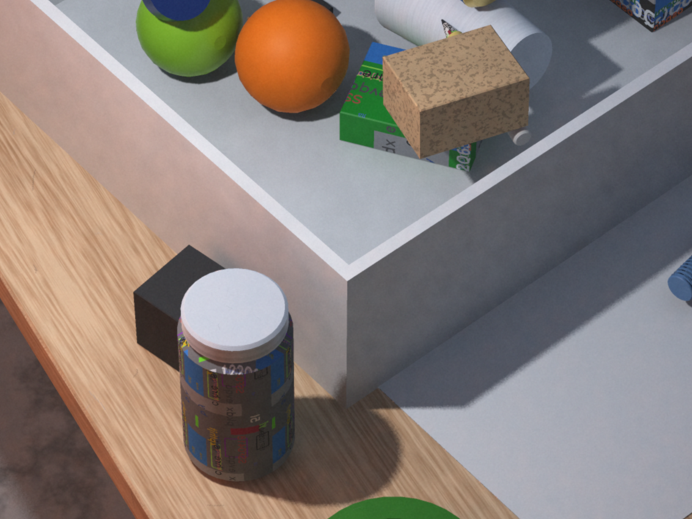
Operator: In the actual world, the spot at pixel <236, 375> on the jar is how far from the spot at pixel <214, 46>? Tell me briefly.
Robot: Roughly 1 foot.
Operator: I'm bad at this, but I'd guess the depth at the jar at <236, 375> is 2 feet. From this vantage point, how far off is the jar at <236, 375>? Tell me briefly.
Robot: Approximately 6 feet.
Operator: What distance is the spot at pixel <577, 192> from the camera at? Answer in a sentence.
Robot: I'd say 6 feet.
